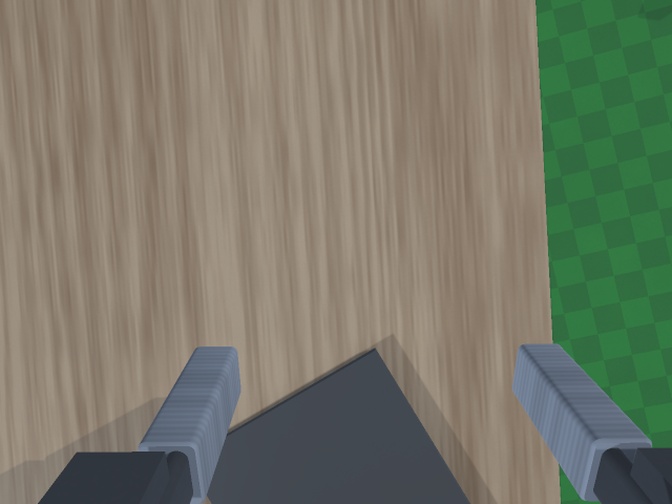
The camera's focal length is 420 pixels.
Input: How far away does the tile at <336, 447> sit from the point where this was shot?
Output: 18.4 centimeters
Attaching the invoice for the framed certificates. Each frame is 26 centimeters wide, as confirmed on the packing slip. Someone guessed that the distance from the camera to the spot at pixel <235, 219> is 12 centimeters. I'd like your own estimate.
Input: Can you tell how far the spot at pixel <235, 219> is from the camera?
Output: 19 centimeters
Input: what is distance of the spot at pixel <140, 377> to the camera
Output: 19.8 centimeters
